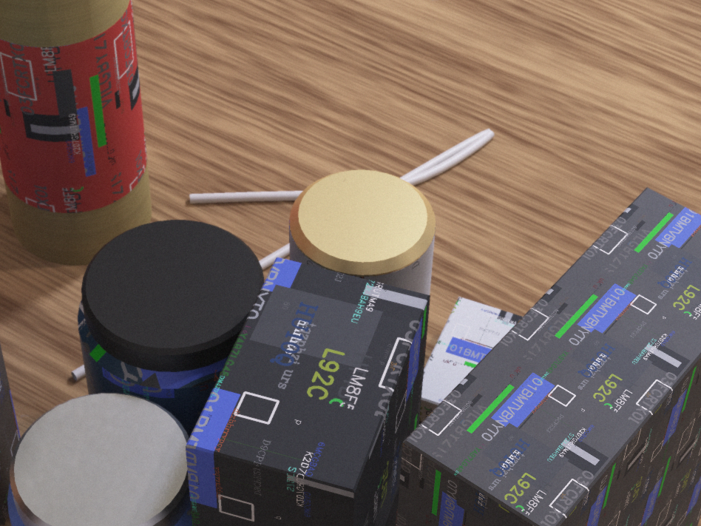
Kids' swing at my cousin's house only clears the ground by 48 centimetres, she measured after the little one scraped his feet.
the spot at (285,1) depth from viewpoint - 103 centimetres.
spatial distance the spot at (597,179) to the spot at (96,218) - 28 centimetres.
